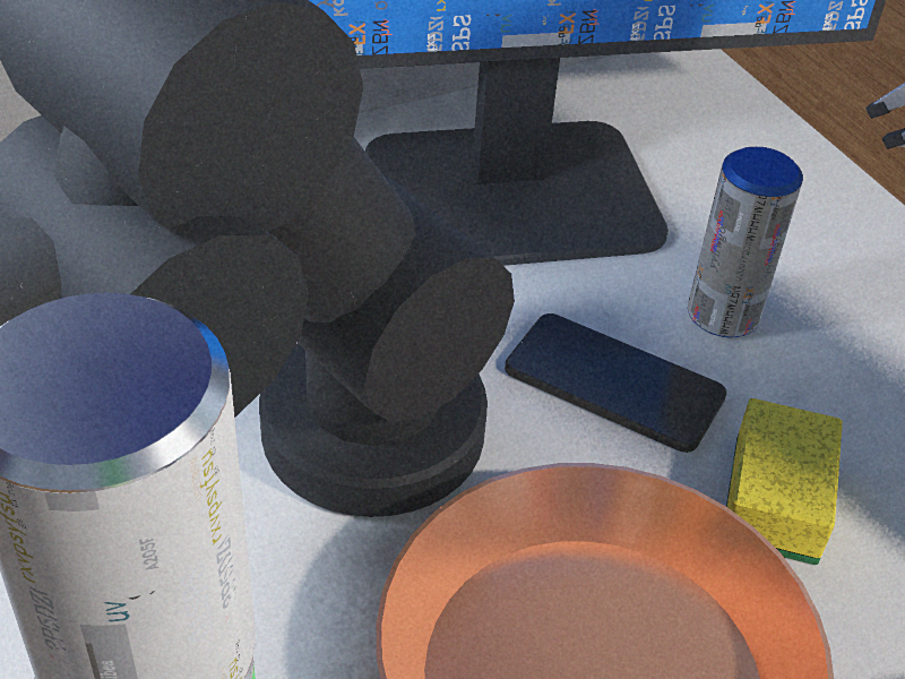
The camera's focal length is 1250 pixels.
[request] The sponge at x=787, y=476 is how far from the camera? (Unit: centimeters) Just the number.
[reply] 75.3
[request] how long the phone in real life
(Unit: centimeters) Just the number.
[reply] 14.1
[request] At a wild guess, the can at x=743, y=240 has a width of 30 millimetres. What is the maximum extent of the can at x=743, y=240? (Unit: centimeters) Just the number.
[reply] 13.8
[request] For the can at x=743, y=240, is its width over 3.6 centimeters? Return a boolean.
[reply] true
